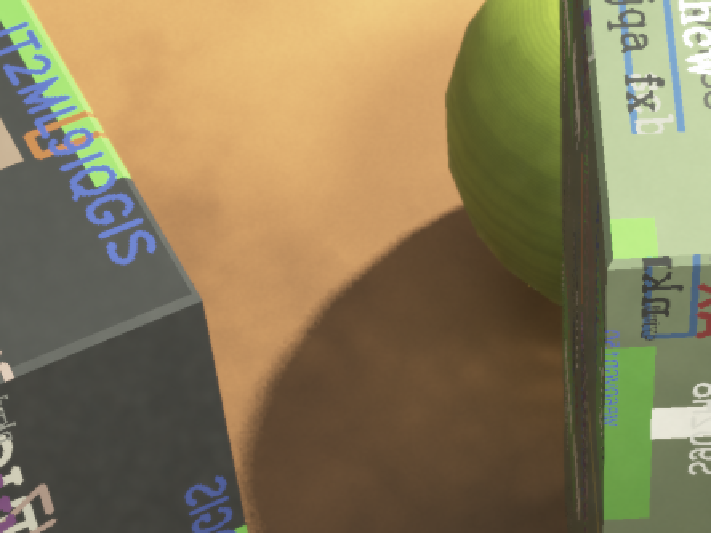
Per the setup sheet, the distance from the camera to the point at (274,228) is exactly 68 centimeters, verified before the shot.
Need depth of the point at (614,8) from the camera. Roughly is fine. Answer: 39 centimeters from the camera.
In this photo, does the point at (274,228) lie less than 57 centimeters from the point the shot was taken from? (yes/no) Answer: No
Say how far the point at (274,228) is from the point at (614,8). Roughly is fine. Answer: Straight line: 30 centimeters.
